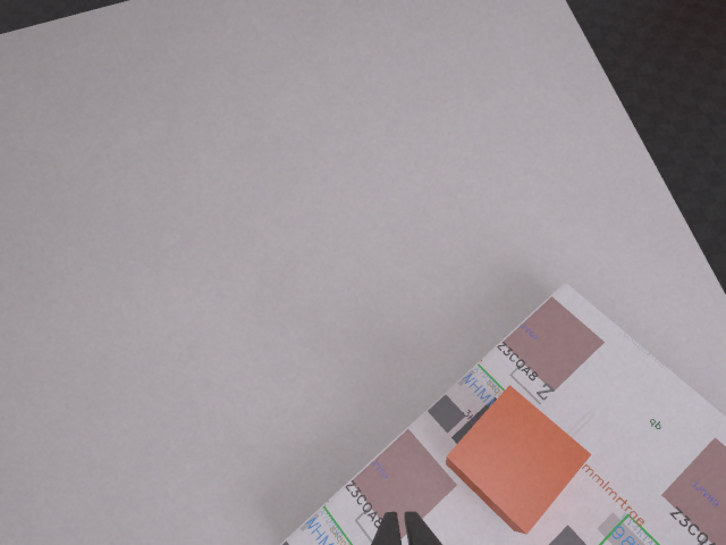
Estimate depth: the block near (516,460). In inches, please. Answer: 9 in.
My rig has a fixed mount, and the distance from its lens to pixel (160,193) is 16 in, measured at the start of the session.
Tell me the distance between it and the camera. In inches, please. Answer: 16 in.
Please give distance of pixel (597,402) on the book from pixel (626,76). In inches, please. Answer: 58 in.
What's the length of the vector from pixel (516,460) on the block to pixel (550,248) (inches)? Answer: 6 in.
